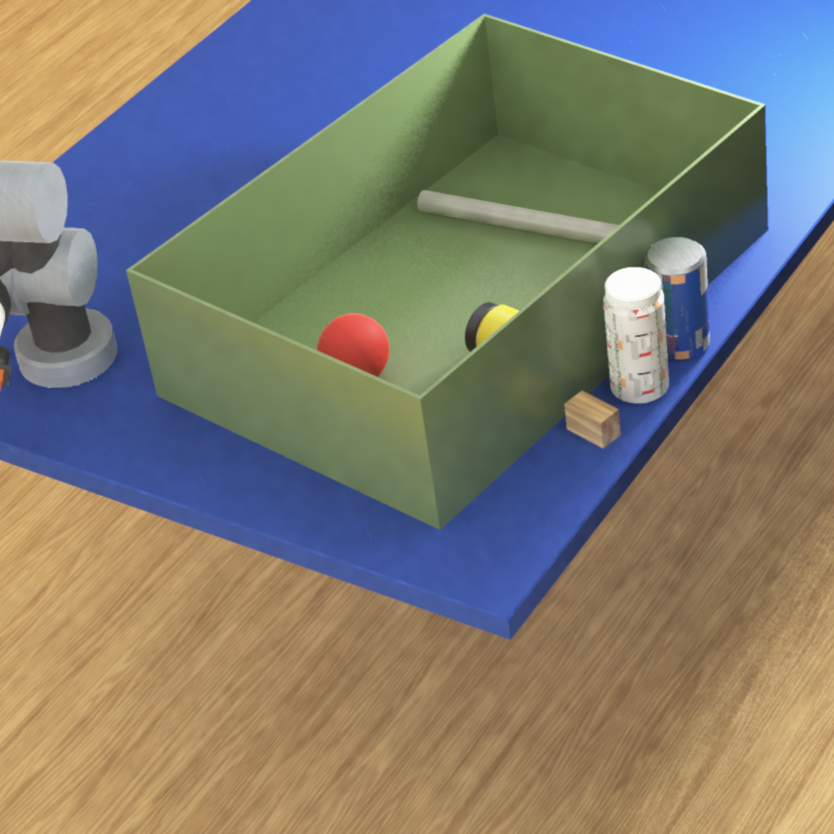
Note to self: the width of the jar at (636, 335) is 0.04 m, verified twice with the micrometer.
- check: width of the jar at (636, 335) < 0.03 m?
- no
